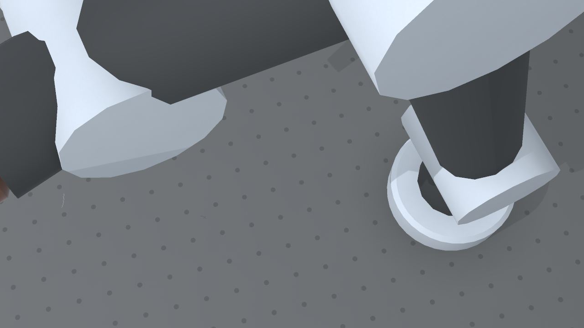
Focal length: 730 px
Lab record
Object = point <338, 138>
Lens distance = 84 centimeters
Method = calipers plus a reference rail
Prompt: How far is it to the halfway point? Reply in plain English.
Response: That would be 42 centimeters.

